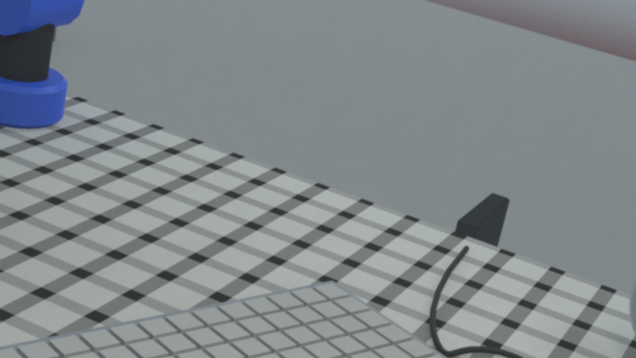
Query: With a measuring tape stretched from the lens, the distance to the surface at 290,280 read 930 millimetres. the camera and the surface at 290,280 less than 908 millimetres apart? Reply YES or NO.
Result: NO
